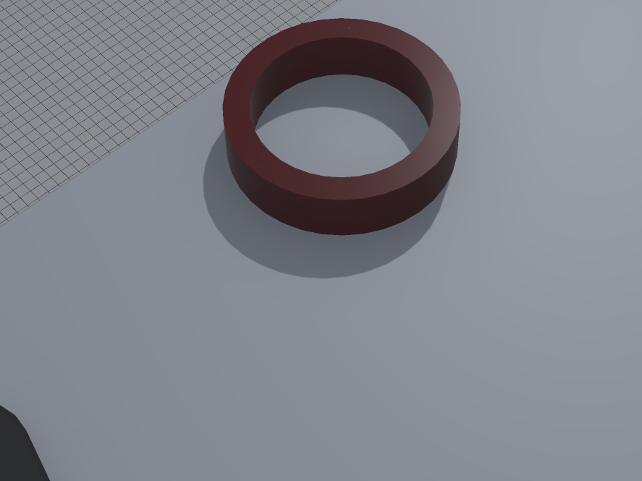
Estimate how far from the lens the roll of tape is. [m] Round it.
approx. 0.67 metres

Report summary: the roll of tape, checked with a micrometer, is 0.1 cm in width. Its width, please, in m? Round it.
0.1 cm can't be right. It looks like about 0.1 metres.

